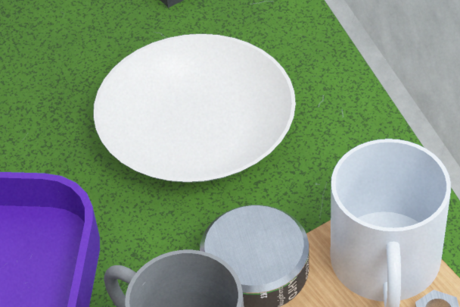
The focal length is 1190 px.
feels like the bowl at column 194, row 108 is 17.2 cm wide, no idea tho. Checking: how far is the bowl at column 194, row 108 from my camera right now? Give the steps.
True span: about 17.2 cm
Opposite edges: (94, 108), (294, 108)
Span in pixels = 294 - 94 = 200 px
Depth = focal length * true span / span in pixels = 1190 * 17.2 / 200 = 102.3 cm
